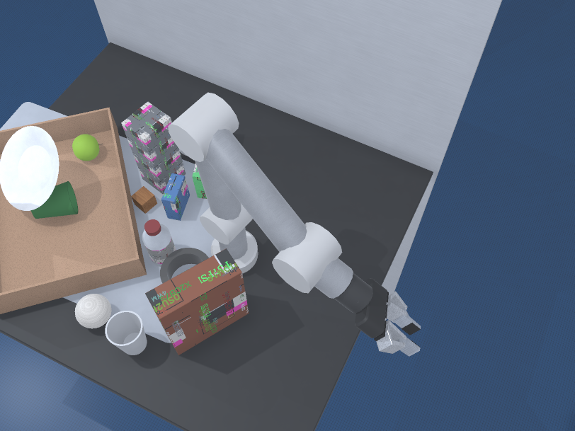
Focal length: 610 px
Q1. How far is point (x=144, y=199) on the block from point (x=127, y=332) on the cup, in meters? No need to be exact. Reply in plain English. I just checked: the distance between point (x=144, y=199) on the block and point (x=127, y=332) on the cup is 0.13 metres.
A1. A string stretched from point (x=144, y=199) on the block to point (x=127, y=332) on the cup would measure 0.13 metres.

